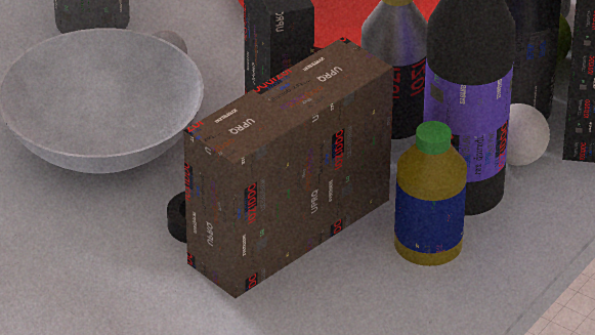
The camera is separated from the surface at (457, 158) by 223 centimetres.
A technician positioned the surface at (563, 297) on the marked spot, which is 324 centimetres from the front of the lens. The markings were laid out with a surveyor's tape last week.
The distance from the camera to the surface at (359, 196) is 230 centimetres.
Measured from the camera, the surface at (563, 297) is 324 centimetres away.
